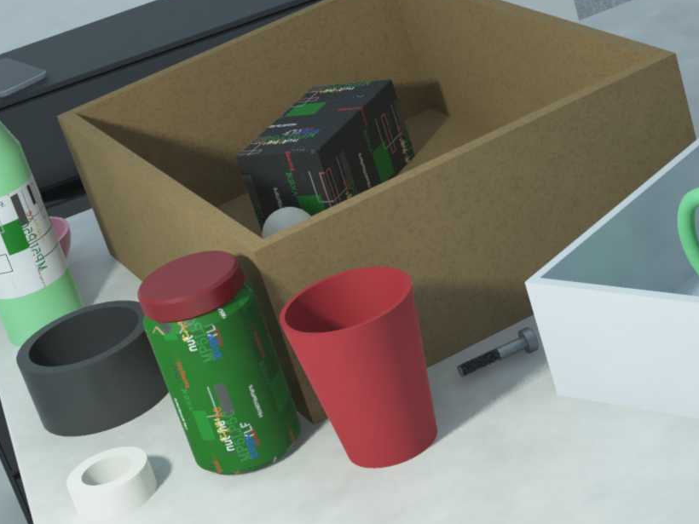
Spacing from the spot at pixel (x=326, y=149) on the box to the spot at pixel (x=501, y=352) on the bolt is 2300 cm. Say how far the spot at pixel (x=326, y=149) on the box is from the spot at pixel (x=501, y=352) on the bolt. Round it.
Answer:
Roughly 29 cm. The 2300 cm figure must have the wrong number or unit.
